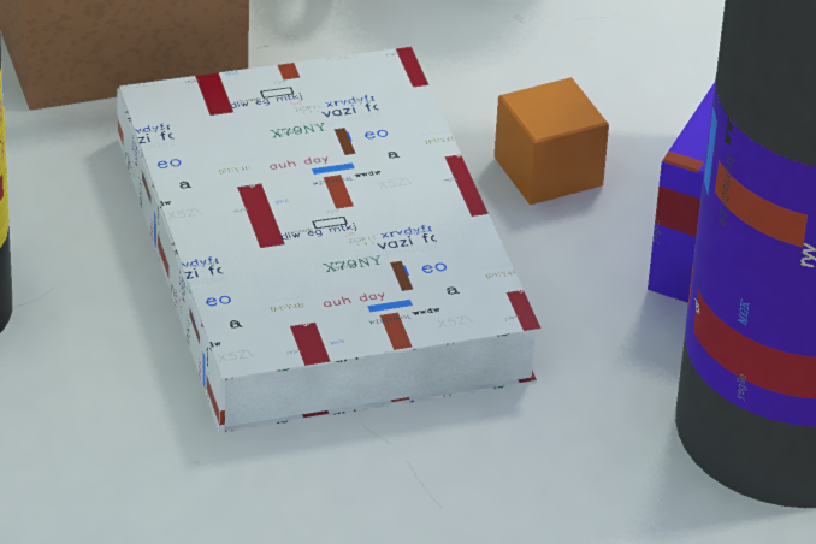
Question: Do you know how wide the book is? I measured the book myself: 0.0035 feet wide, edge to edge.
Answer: Roughly 0.4 feet. The 0.0035 feet figure must have the wrong number or unit.

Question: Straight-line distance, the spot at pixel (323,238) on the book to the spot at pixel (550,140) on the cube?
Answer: 0.3 feet

